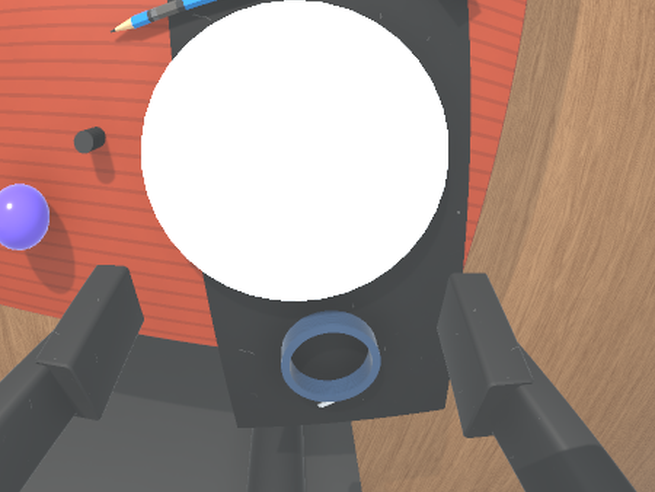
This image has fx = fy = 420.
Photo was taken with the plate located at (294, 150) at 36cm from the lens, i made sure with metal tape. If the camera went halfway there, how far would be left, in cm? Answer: 18cm
